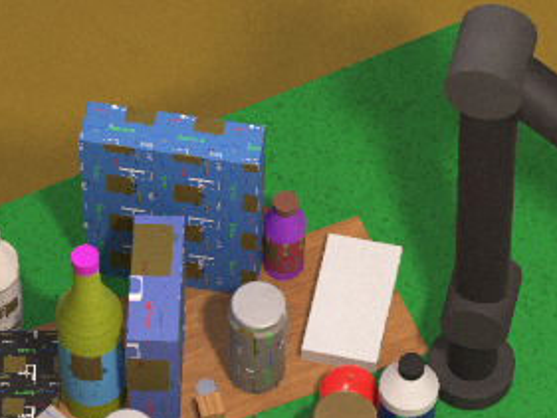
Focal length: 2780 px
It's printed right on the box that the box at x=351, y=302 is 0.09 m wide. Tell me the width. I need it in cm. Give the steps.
Real size = 9.0 cm (as stated)
No estimate is needed, so the answer is 9.0 cm.
